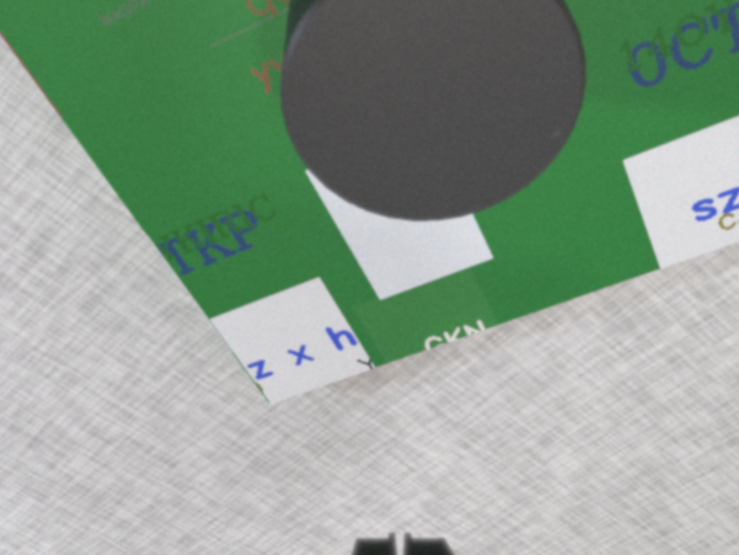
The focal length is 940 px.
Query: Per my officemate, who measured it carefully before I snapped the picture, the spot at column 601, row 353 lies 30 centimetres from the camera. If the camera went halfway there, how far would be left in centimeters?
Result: 15
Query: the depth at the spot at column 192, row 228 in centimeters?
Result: 24.9
